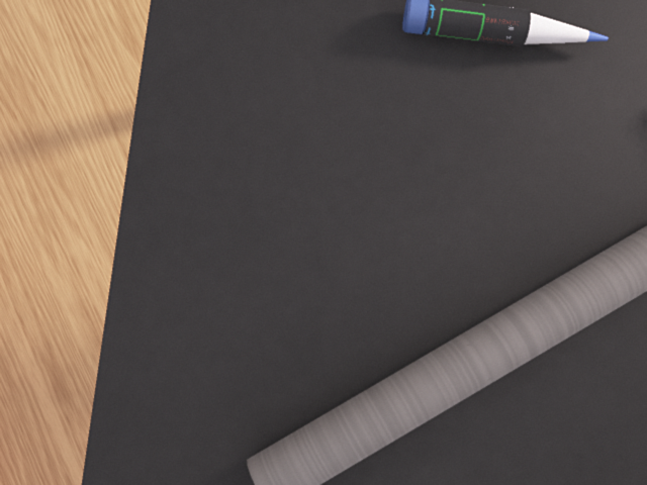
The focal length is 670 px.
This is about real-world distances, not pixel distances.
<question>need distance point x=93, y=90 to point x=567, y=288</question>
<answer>Roughly 45 cm.</answer>
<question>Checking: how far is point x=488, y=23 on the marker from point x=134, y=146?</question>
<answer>roughly 17 cm</answer>
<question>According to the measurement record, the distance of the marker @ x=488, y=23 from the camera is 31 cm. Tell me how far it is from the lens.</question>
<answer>Depth: 31 cm.</answer>
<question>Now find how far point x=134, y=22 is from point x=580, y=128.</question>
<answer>Straight line: 42 cm.</answer>
